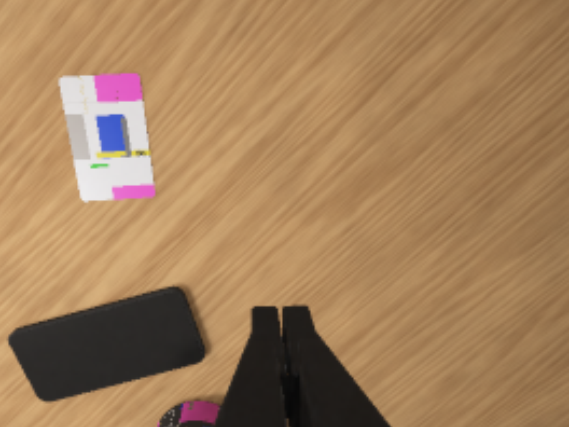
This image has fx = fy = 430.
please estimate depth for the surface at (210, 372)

Approximately 354mm.

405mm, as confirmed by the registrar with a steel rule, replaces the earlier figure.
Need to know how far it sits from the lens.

That's 405mm.

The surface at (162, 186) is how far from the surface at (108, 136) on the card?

Straight line: 57mm.

